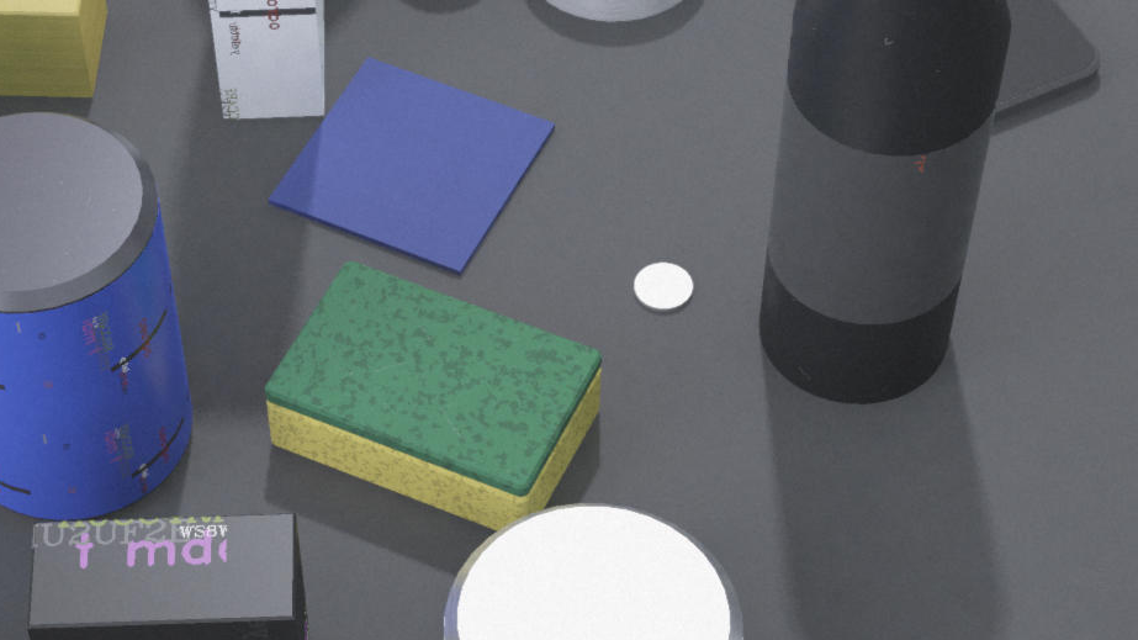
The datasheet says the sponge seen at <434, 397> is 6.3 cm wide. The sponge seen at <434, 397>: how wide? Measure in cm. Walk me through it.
True span ≈ 6.3 cm, as given
There's nothing to calculate: the width is 6.3 cm.
